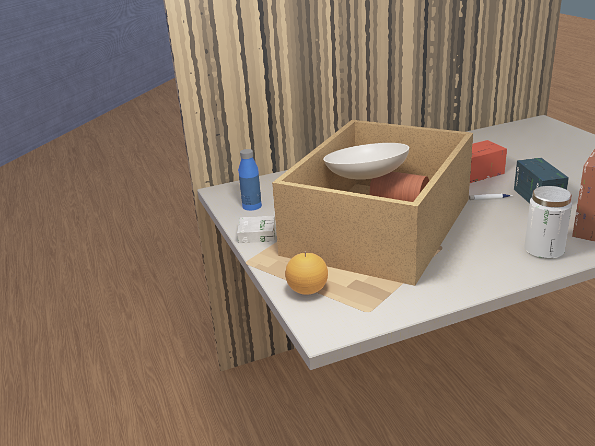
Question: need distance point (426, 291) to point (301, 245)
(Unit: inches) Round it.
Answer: 11

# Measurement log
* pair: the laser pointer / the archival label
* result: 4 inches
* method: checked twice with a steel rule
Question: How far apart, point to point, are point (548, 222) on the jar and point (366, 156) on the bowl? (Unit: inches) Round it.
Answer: 17

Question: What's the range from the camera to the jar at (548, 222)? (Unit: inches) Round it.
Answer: 48

